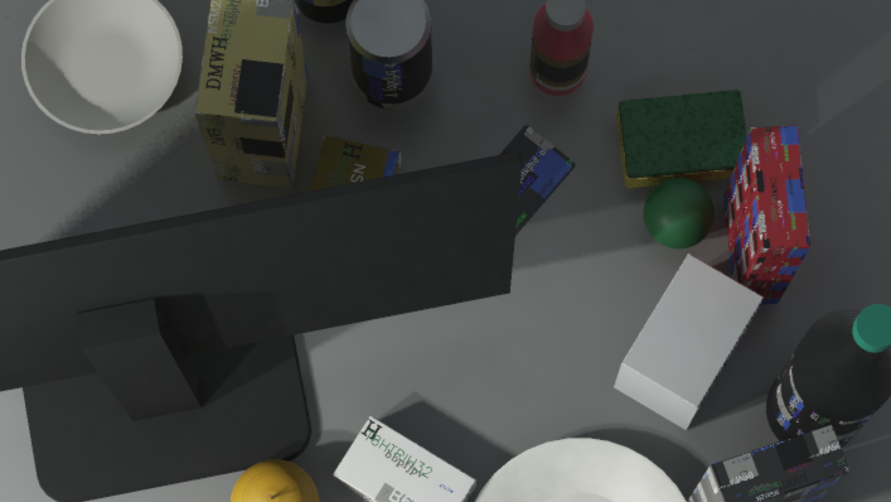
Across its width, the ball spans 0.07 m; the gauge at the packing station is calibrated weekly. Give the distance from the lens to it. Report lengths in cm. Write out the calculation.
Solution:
Actual size ≈ 7.0 cm (from the question)
Endpoints: (644, 213), (713, 213)
Apparent size = 713 − 644 = 69 px
Focal length ≈ 2380 px
Distance = focal length × actual size ÷ apparent size = 2380 × 7.0 ÷ 69 = 241.4 cm
